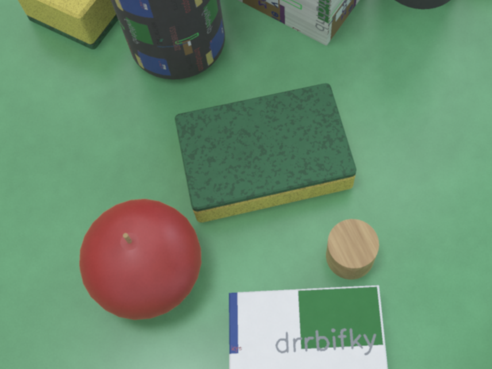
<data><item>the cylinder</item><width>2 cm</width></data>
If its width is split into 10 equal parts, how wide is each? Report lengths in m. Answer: Going by the figure you gave, it's 0.002 metres.
